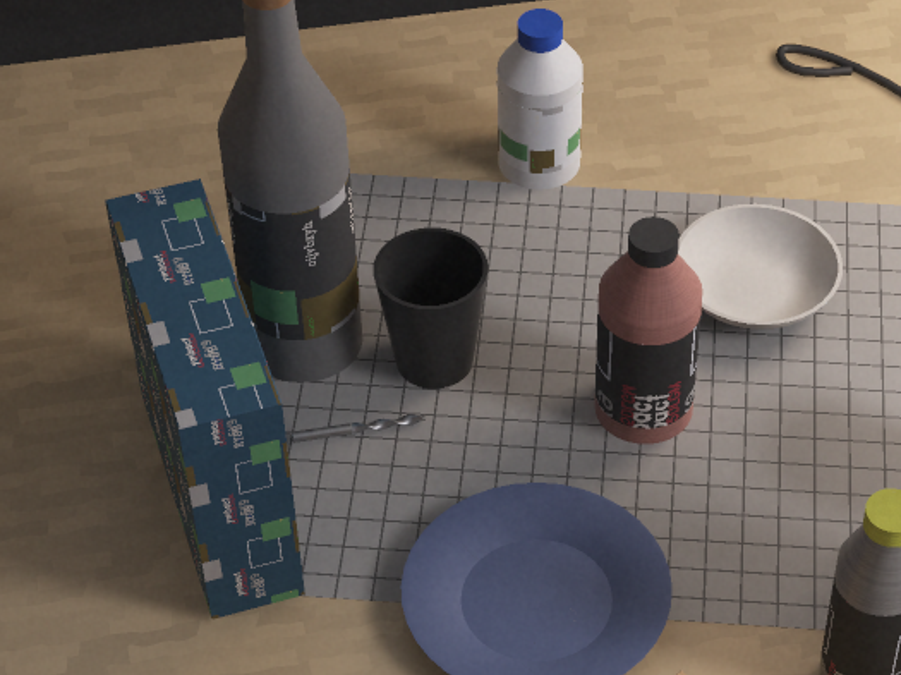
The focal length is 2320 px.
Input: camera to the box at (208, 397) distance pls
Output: 4.1 feet
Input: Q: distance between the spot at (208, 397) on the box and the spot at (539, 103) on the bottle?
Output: 1.3 feet
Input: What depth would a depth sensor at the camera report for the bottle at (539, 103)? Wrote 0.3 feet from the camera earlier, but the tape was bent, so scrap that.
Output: 5.1 feet
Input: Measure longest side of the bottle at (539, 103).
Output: 0.4 feet
